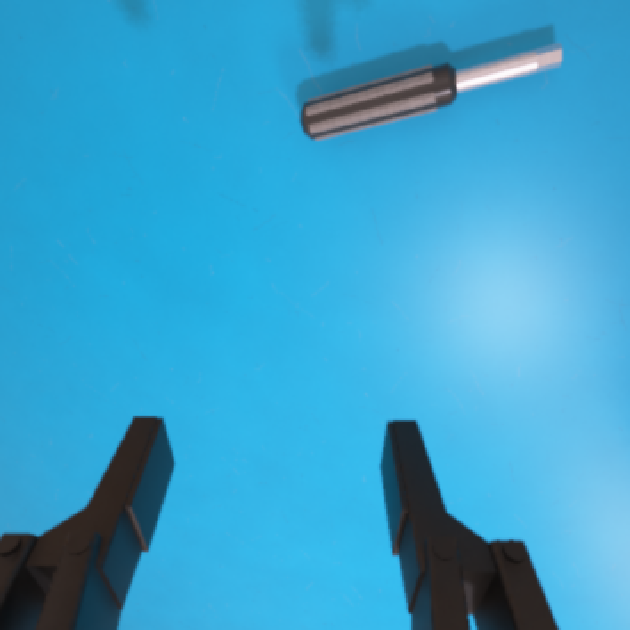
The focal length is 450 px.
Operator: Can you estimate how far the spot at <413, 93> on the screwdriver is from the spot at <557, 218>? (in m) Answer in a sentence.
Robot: Between the spot at <413, 93> on the screwdriver and the spot at <557, 218>, the distance is 0.103m.
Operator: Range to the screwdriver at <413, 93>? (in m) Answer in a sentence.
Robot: The range from the camera to the screwdriver at <413, 93> is 0.216m.
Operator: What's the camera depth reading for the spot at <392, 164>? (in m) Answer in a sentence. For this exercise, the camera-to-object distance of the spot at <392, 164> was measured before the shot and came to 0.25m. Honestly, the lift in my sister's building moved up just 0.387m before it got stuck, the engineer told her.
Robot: The spot at <392, 164> is at a depth of 0.25m.
